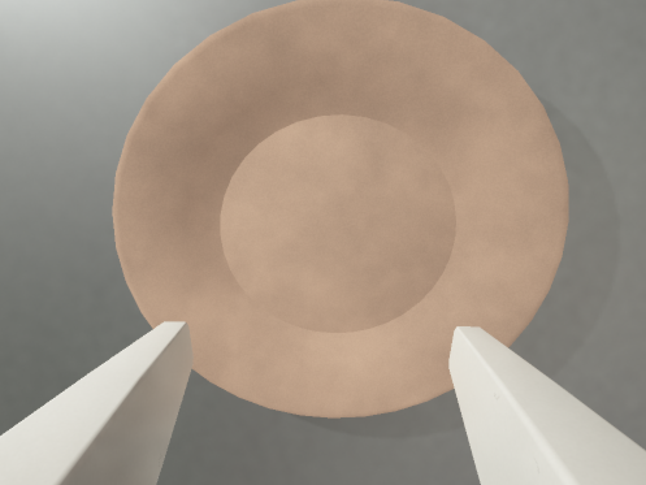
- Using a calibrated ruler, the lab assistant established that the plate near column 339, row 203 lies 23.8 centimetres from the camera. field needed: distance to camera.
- 23.8 centimetres
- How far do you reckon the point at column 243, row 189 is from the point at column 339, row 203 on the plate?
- 5.4 centimetres
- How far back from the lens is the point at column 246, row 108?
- 21.1 centimetres
